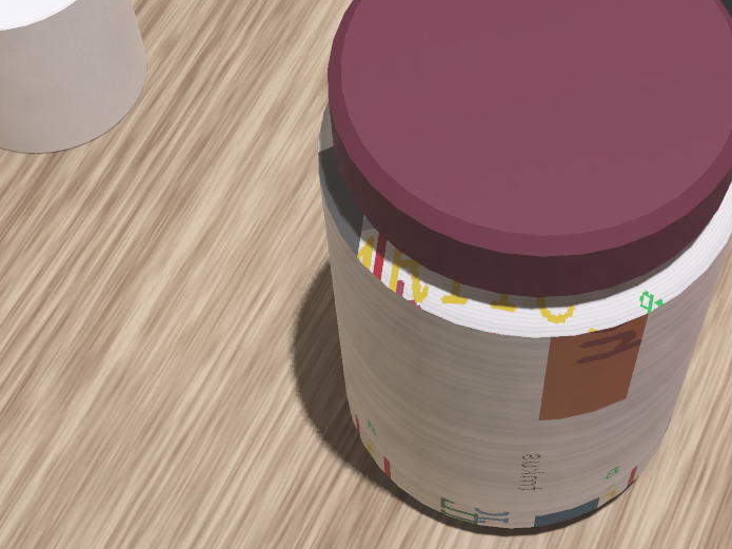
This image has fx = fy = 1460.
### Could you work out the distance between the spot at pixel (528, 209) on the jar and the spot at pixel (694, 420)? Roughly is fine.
4 inches

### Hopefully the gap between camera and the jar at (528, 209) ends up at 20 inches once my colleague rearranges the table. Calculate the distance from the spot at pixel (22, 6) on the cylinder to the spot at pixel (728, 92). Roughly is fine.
6 inches

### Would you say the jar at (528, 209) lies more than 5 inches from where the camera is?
yes

